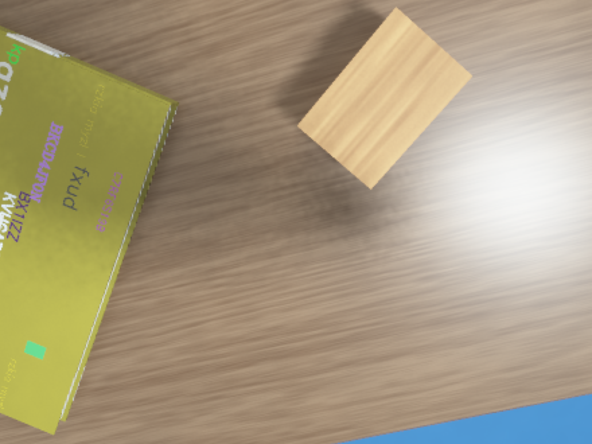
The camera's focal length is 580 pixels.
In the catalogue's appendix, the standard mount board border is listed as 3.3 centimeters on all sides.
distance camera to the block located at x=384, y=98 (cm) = 18.5
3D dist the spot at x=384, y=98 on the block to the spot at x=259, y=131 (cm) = 6.1
